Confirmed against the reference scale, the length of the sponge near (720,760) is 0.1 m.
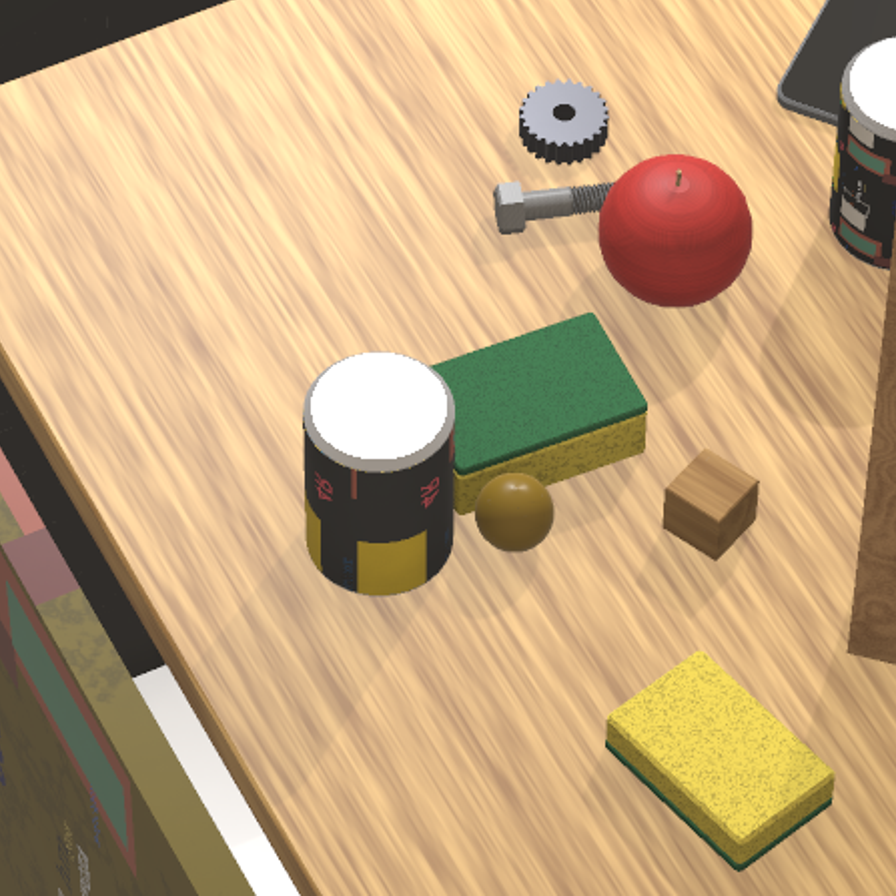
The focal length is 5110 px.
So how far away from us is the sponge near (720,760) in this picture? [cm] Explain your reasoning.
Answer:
True size ≈ 10.0 cm (given)
Endpoints: (646, 690), (795, 831)
Size in the image = √((795 - 646)² + (831 - 690)²) = 205 px
Distance from the camera = focal length × true size / size in the image = 5110 × 10.0 / 205 = 249.3 cm
